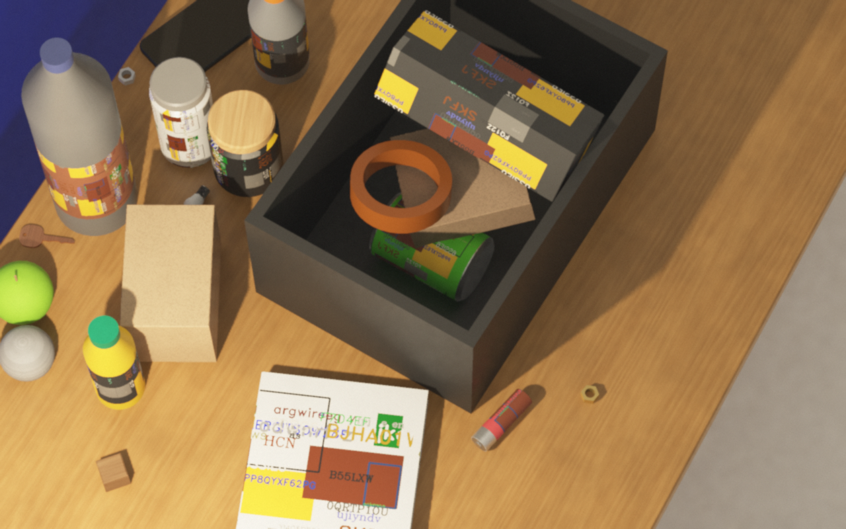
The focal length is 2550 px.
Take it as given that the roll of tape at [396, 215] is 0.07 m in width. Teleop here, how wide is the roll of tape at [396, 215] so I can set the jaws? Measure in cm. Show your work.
Physical size ≈ 7.0 cm (as stated)
Answer: 7.0 cm
